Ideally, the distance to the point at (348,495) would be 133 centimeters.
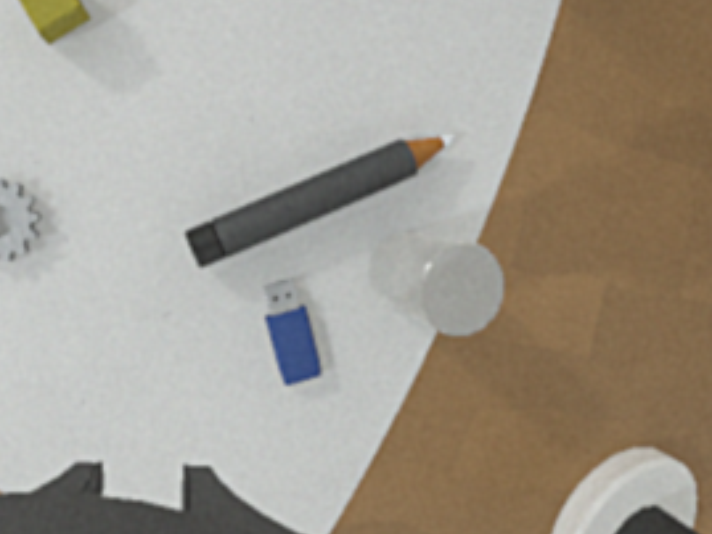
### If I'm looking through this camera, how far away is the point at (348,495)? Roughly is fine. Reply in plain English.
The camera is separated from the point at (348,495) by 27 centimeters.

